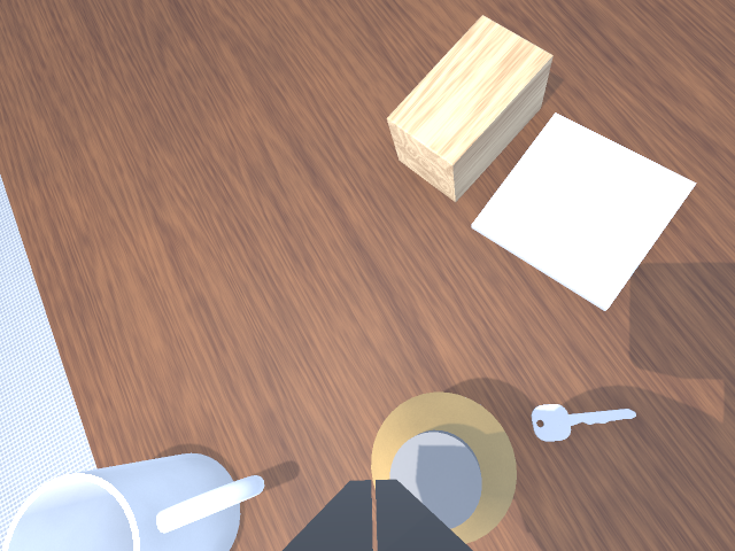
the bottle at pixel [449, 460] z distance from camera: 159 millimeters.
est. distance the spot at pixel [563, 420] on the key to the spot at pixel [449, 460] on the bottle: 132 millimeters.
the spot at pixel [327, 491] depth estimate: 282 millimeters.
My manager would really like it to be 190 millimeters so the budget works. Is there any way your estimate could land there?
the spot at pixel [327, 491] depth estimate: 282 millimeters.
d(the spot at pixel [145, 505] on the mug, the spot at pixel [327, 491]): 103 millimeters.
